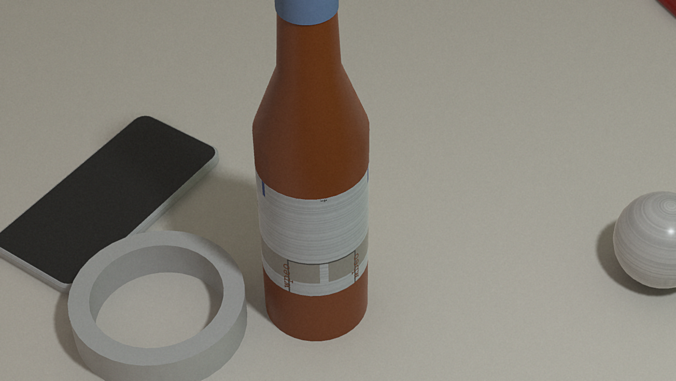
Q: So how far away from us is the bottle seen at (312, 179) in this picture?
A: 63.4 cm
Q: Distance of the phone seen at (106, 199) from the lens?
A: 79.5 cm
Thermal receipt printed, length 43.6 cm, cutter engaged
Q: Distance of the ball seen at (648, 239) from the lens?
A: 71.5 cm
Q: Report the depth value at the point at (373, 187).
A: 81.3 cm
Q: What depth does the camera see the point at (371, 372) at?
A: 71 cm
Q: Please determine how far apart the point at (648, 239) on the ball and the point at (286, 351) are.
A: 21.4 cm
